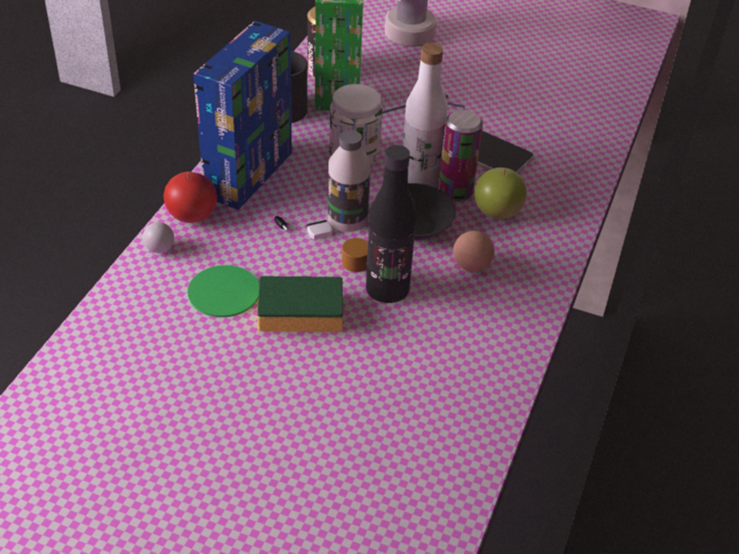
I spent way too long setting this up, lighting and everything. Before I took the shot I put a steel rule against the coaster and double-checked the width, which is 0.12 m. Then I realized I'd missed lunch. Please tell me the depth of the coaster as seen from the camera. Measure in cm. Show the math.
True size: about 12.0 cm (as stated)
Edge pixels: (188, 291), (258, 291)
Size in the image = 258 - 188 = 70 px
Focal length: about 1070 px
Distance from the camera = focal length * true size / size in the image = 1070 * 12.0 / 70 = 183.4 cm
